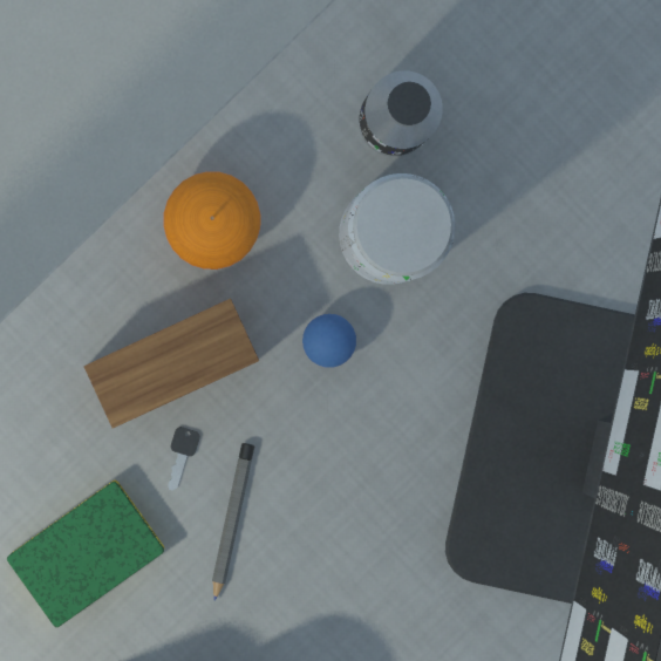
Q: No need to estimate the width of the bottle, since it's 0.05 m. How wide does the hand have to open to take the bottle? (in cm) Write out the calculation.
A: Real size = 5.0 cm (given)
There's nothing to calculate: the width is 5.0 cm.
